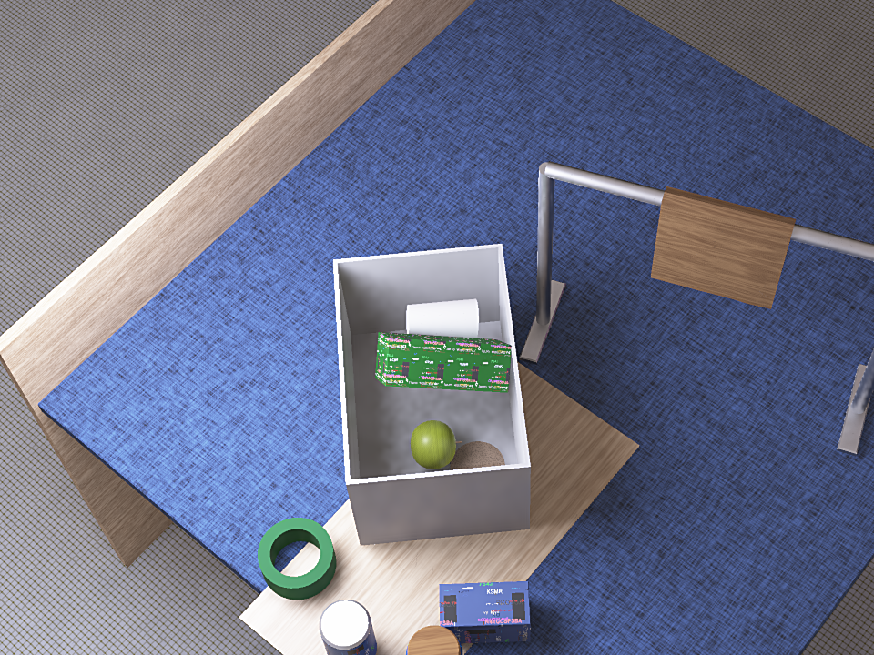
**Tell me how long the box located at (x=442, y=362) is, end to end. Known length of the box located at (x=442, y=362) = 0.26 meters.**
0.26 meters

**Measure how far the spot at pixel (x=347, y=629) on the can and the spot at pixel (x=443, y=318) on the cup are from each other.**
0.65 meters

